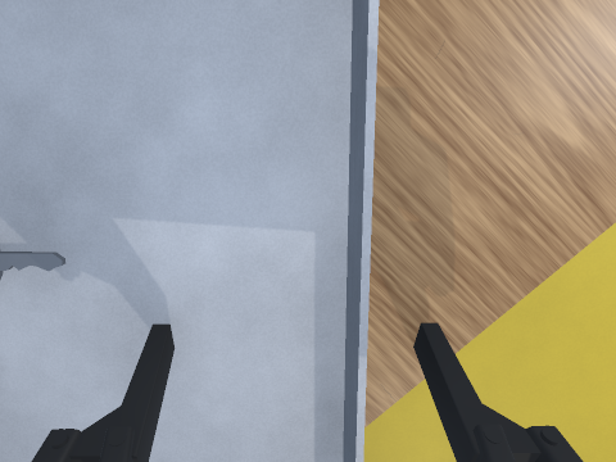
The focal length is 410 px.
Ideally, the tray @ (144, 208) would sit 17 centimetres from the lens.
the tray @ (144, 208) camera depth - 13.3 centimetres
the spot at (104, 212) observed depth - 13.3 centimetres
